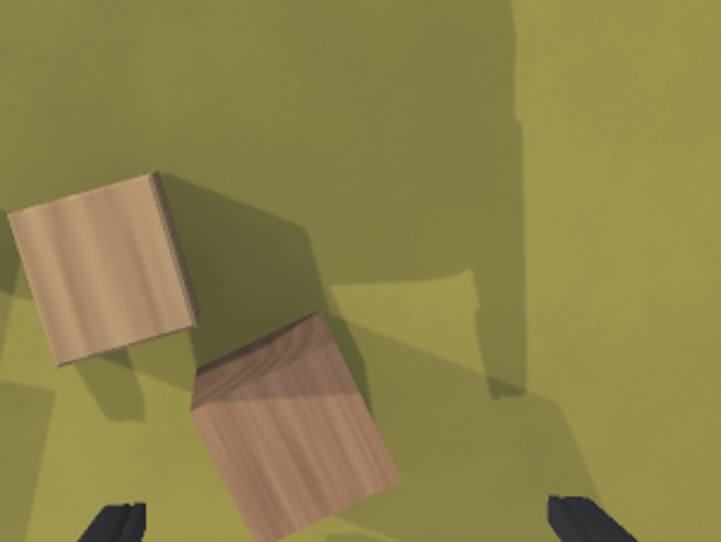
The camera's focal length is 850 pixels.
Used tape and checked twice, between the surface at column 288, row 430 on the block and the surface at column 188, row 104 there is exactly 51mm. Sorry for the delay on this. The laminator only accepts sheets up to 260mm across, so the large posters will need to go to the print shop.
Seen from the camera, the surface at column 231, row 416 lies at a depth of 114mm.
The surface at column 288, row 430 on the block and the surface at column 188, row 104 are 51mm apart.
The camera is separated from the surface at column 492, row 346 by 141mm.
